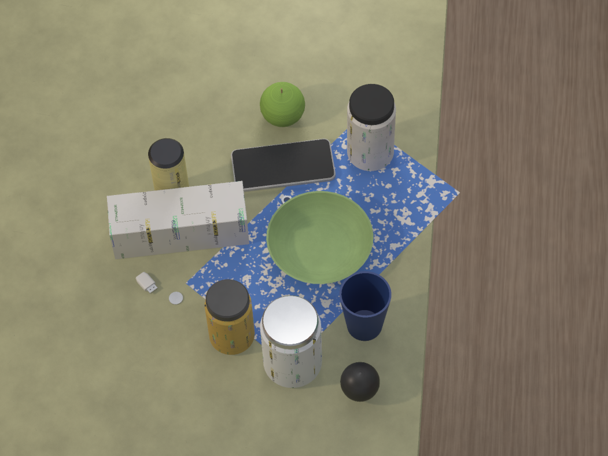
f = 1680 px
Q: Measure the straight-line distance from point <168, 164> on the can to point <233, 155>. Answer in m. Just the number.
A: 0.18
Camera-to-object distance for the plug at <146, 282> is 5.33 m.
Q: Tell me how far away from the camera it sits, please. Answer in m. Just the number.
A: 5.33
